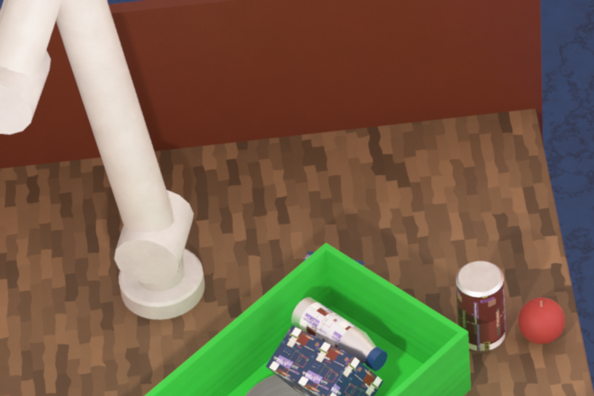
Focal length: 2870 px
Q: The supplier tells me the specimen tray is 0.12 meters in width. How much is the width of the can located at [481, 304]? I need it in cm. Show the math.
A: Depth ≈ 392.9 cm
Endpoints: (457, 307), (503, 305)
Size in pixels = √((503 - 457)² + (307 - 305)²) = 46 px
Actual size = depth × size in pixels / focal length = 392.9 × 46 / 2870 = 6.3 cm
